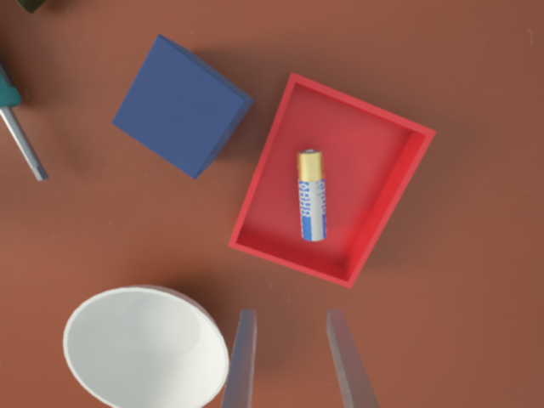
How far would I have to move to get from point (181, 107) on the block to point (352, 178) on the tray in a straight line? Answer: 0.13 meters.
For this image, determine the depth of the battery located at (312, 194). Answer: 0.212 meters.
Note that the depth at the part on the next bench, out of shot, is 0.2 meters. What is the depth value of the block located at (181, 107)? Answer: 0.163 meters.
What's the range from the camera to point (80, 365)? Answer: 0.252 meters.
